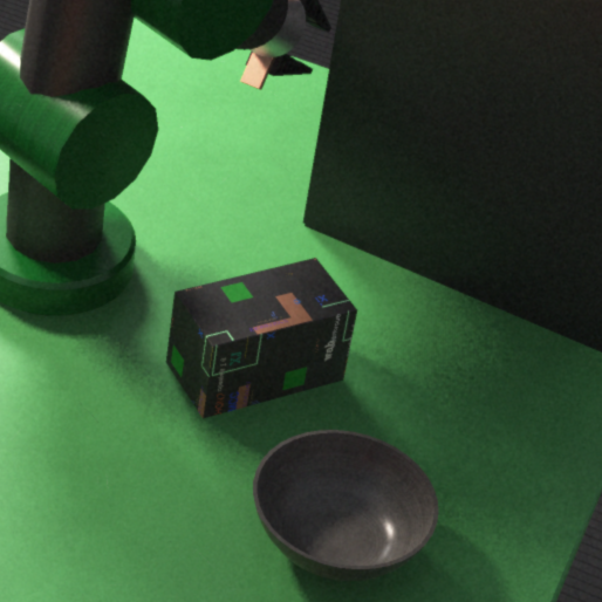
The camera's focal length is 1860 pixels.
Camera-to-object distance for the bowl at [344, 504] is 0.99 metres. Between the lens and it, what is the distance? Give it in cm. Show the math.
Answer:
Depth ≈ 99.0 cm (given)
So the depth is 99.0 cm.
